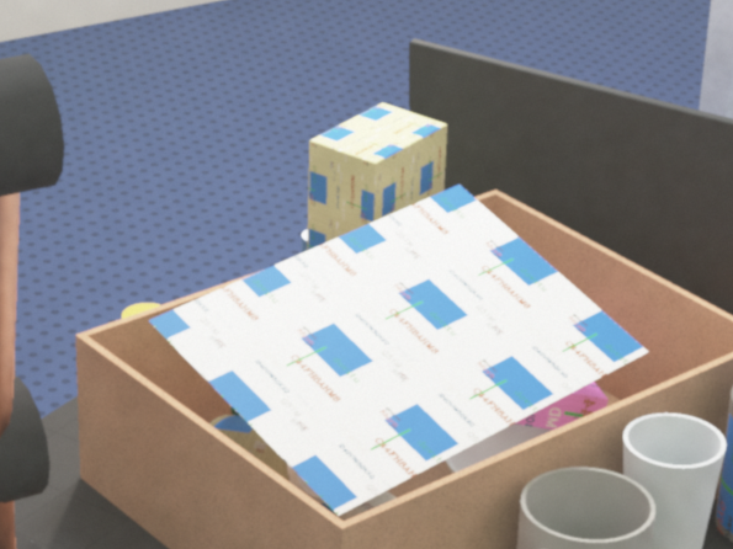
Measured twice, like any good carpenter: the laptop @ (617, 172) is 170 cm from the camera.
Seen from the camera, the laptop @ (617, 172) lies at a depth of 170 cm.
